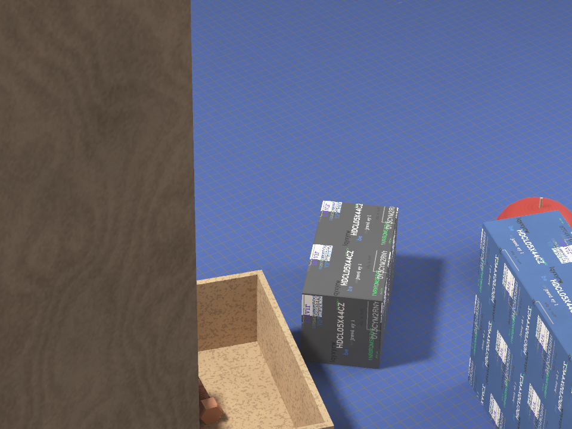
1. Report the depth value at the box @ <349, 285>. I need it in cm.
147.9 cm or so.
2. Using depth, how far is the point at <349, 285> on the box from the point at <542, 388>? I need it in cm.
The distance is about 21.5 cm.
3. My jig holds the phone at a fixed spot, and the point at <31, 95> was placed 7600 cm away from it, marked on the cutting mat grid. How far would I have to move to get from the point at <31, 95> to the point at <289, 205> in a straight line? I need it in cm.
101 cm
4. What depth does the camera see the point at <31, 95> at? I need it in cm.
Roughly 69.6 cm. The 7600 cm figure must have the wrong number or unit.
